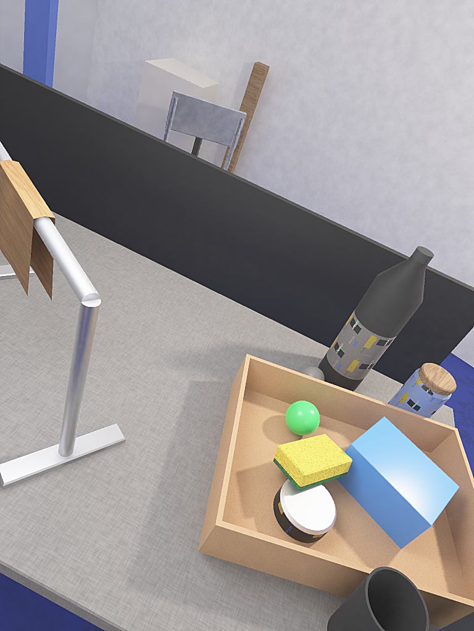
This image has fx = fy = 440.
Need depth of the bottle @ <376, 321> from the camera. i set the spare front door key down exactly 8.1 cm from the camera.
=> 76.2 cm
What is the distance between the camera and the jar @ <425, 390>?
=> 74.9 cm
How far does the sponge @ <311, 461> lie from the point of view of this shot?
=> 62.9 cm
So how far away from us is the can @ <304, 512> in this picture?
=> 59.9 cm
